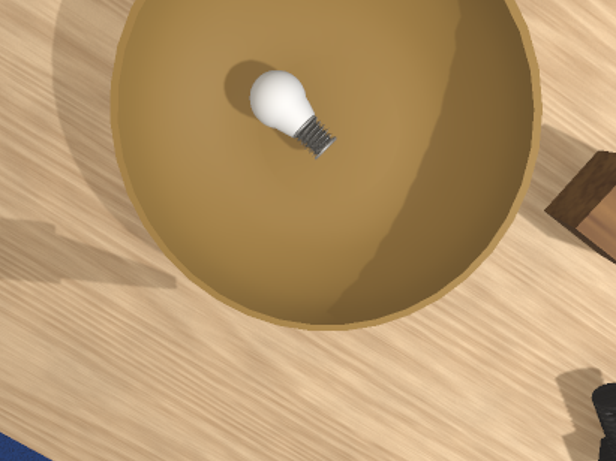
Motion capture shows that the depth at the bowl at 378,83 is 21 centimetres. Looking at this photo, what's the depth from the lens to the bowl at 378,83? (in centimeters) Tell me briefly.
21 centimetres, as you mentioned.
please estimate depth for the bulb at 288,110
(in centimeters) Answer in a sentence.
The camera is 19.6 centimetres from the bulb at 288,110.
